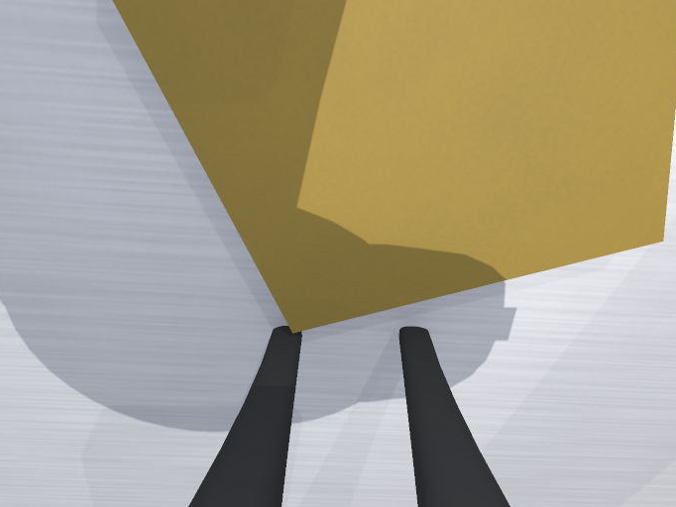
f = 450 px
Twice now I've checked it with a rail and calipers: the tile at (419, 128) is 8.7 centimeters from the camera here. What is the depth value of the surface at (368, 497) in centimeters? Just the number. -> 18.4
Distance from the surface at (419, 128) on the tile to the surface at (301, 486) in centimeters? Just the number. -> 15.3
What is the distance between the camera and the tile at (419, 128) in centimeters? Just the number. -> 8.7
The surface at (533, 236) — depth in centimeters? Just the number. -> 10.1
